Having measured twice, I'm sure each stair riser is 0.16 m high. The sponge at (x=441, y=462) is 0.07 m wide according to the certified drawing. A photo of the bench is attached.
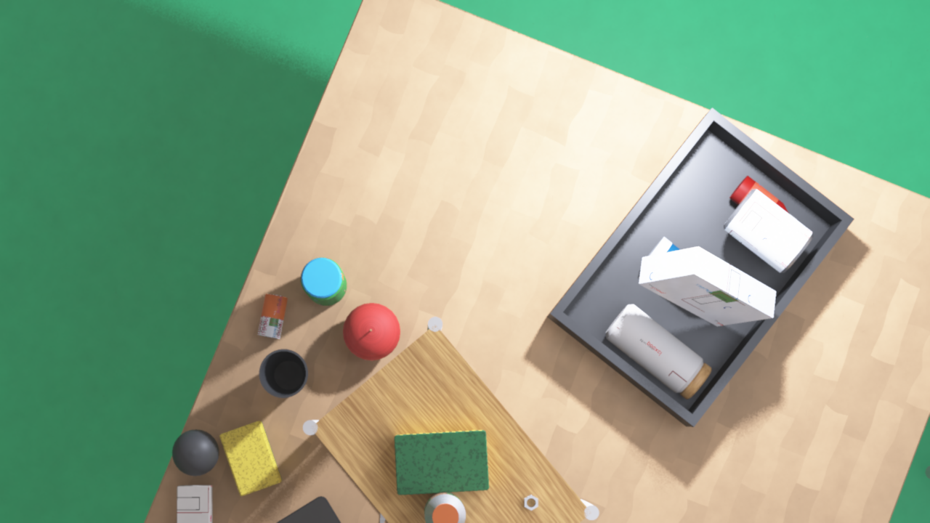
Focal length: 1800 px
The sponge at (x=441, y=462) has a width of 0.07 m.
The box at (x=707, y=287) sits 2.46 m from the camera.
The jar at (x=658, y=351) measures 0.06 m across.
